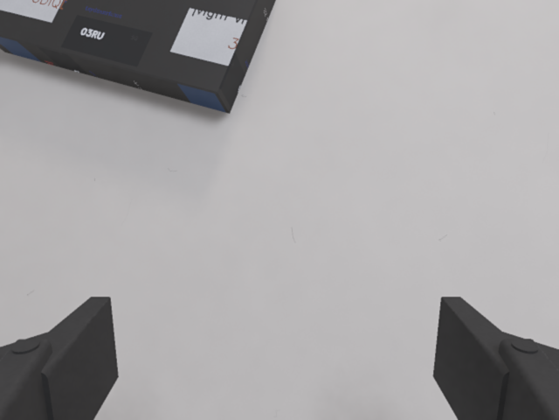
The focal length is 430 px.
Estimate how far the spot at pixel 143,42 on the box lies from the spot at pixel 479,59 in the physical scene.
0.171m
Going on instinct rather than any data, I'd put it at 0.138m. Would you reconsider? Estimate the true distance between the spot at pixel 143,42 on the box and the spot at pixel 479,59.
0.171m
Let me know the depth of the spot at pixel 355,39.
0.228m
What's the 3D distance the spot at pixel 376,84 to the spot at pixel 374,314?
0.115m
